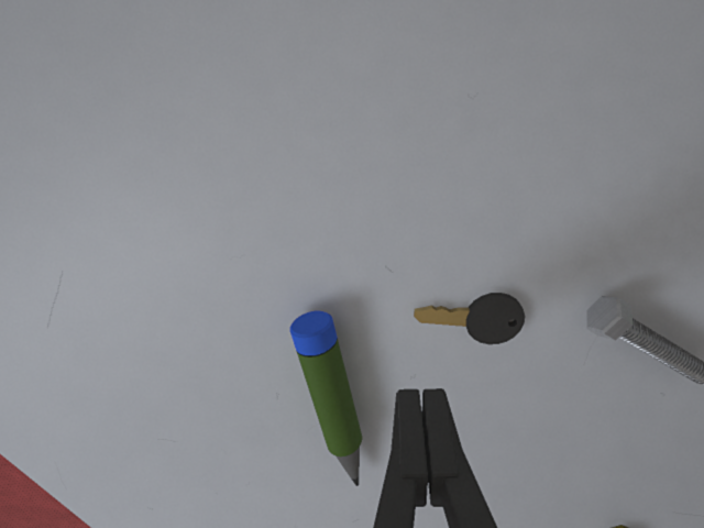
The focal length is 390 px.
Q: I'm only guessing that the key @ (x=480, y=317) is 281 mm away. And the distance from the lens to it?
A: 159 mm
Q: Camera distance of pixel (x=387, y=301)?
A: 164 mm
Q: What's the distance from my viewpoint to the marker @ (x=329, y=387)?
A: 166 mm
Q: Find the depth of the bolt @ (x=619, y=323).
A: 141 mm
